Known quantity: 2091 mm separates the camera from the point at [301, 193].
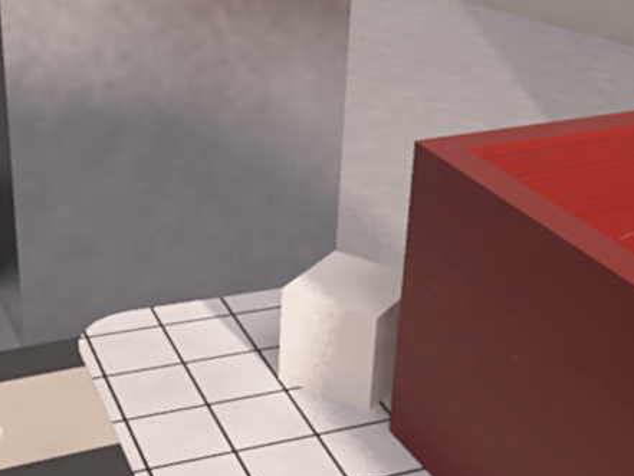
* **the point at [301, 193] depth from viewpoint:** 2091 mm.
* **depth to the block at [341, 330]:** 285 mm.
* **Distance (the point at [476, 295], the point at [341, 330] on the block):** 55 mm.
